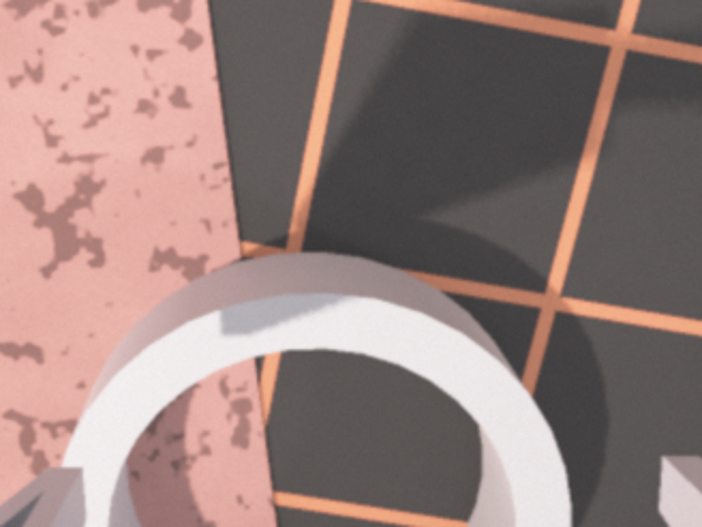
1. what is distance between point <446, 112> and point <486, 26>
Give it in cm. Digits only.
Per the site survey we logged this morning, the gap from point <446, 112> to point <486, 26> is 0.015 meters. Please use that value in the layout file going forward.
1.5
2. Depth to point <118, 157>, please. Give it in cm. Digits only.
13.7
